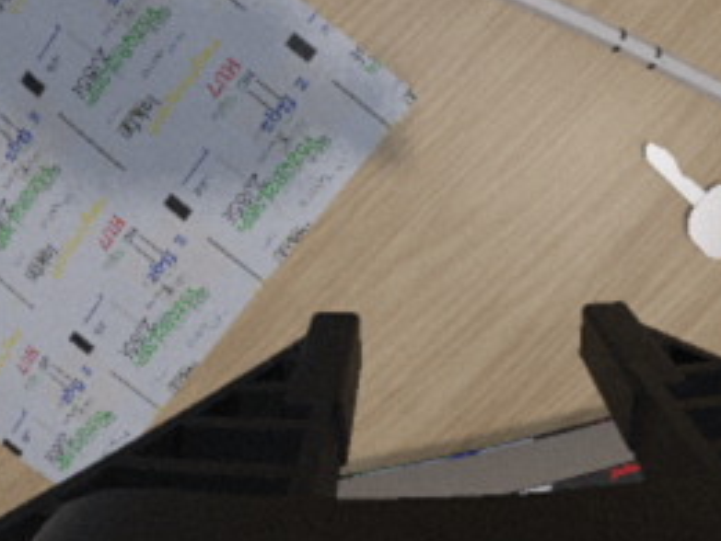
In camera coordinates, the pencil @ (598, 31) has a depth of 8 in.
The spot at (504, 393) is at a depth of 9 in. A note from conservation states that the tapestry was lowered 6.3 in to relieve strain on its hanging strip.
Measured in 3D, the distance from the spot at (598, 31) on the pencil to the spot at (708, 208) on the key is 3 in.
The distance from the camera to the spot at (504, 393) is 9 in.
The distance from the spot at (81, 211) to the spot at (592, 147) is 6 in.
